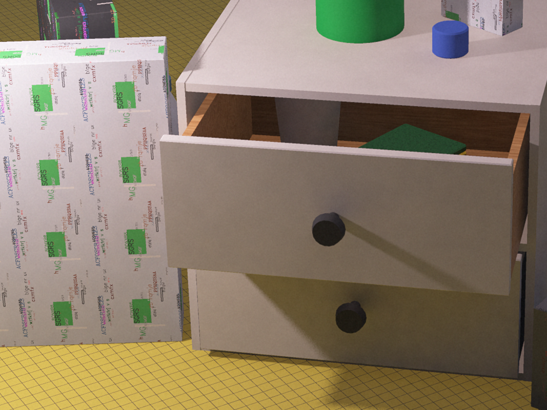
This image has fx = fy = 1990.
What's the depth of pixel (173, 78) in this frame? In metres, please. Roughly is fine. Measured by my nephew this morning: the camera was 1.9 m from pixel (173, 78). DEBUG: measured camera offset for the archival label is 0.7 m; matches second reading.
1.9 m
